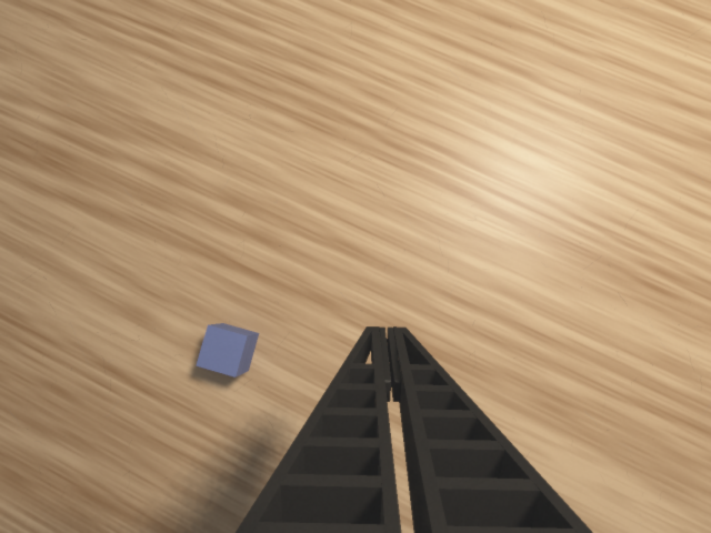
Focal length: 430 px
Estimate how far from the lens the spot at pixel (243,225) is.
The depth of the spot at pixel (243,225) is 30.8 cm.
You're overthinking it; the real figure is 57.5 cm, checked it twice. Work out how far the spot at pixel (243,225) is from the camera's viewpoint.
Along the camera's viewing axis, the spot at pixel (243,225) is 57.5 cm out.
